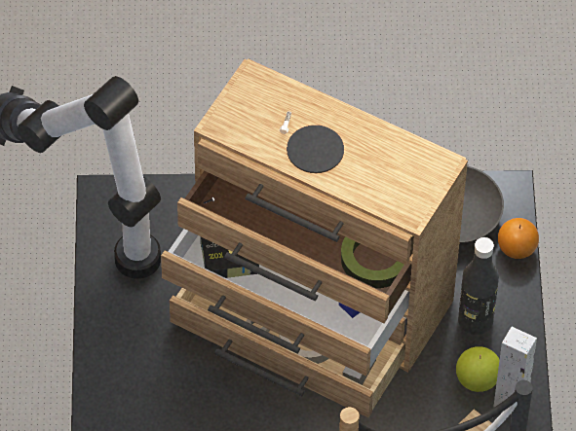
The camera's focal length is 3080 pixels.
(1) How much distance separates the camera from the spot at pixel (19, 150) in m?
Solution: Around 6.45 metres.
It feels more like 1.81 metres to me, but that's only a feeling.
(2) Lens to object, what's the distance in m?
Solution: That's 6.45 metres.
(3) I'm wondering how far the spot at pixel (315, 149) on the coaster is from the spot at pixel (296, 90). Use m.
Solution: Approximately 0.12 metres.
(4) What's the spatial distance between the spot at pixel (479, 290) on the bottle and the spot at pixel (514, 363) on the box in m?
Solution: Roughly 0.16 metres.
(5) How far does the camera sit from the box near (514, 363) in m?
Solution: Estimated at 4.98 metres.
